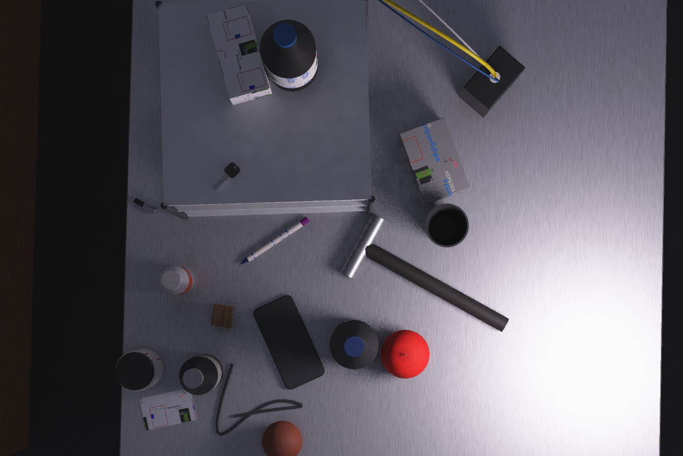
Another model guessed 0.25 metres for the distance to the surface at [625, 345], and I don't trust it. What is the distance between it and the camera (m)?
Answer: 2.87 metres
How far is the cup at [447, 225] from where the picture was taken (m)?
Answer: 2.88 metres
